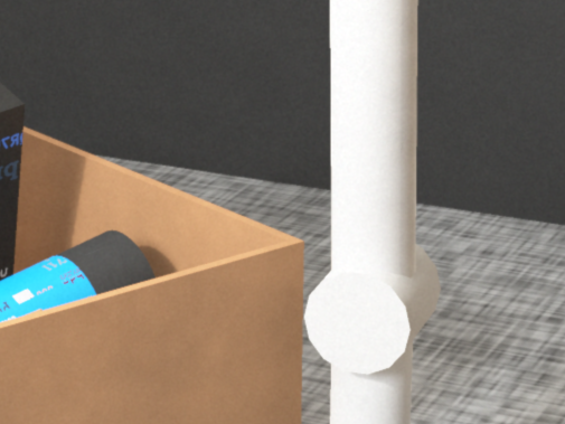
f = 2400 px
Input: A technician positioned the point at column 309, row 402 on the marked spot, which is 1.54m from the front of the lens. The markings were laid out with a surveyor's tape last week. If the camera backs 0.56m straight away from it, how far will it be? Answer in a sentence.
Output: It works out to 2.1m.
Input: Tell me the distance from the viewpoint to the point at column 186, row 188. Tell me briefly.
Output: 1.94m.
